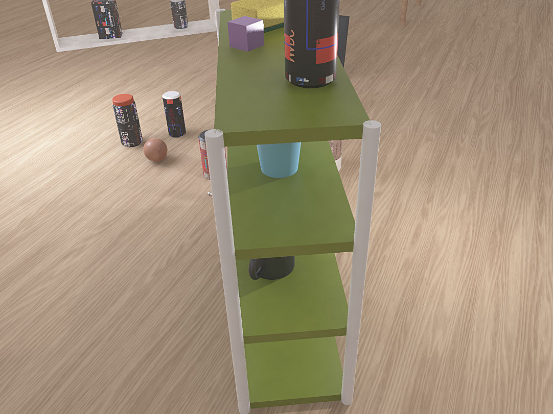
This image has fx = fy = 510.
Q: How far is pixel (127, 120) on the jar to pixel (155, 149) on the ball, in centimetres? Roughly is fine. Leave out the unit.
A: 15
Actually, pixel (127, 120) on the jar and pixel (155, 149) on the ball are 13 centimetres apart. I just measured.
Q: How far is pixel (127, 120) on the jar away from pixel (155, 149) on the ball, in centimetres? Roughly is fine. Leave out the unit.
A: 13
